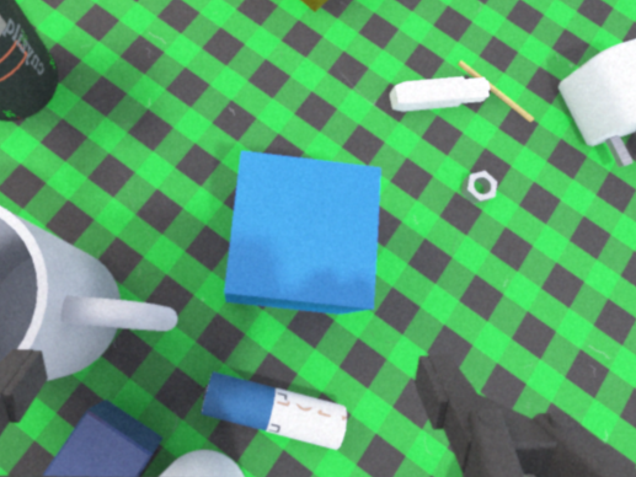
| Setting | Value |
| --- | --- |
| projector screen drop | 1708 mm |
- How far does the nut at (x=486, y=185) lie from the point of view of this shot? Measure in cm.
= 29.4
